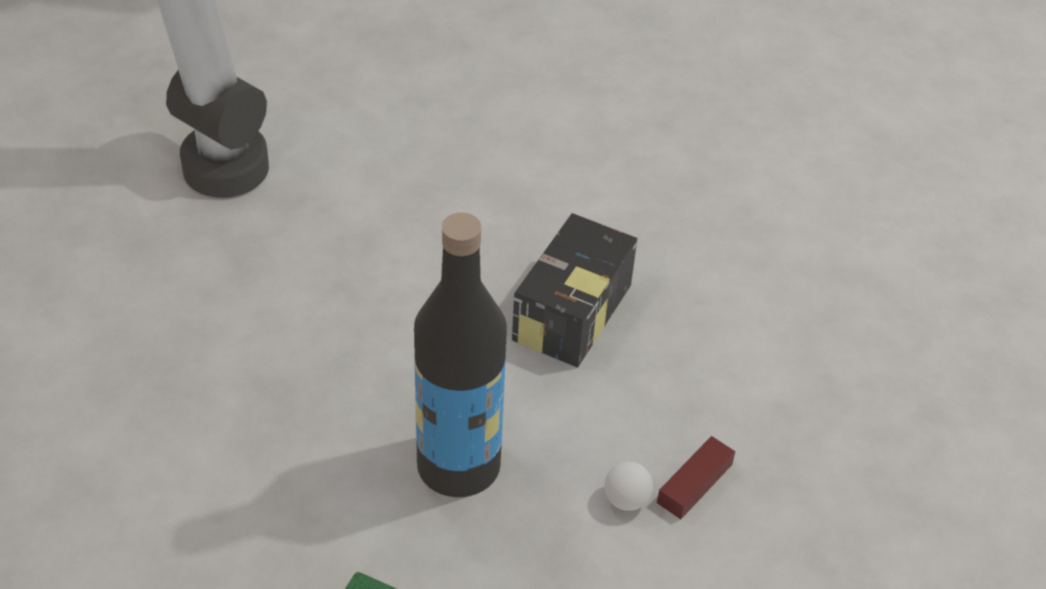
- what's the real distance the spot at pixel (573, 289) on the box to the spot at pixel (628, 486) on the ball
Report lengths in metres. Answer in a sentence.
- Measured in 3D, the distance from the spot at pixel (573, 289) on the box to the spot at pixel (628, 486) on the ball is 0.21 m.
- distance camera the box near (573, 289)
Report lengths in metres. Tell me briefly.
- The camera depth at the box near (573, 289) is 1.42 m.
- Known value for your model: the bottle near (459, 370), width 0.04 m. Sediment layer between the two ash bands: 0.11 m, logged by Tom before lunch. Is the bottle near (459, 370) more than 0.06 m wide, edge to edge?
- No.
